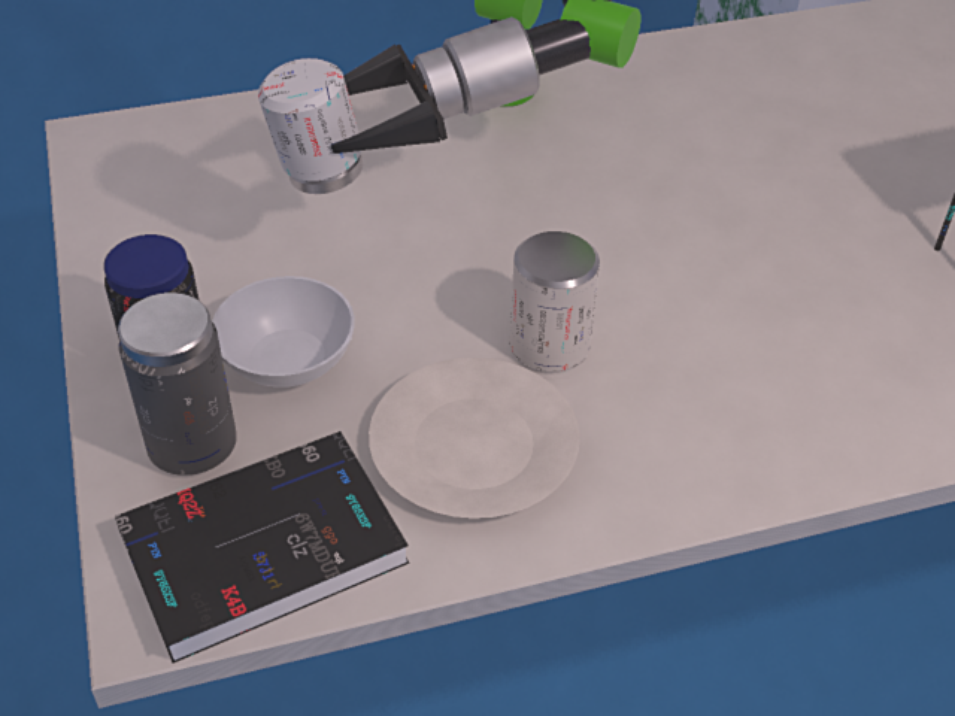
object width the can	71 millimeters
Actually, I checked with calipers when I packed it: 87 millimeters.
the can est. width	87 millimeters
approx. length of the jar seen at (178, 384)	190 millimeters
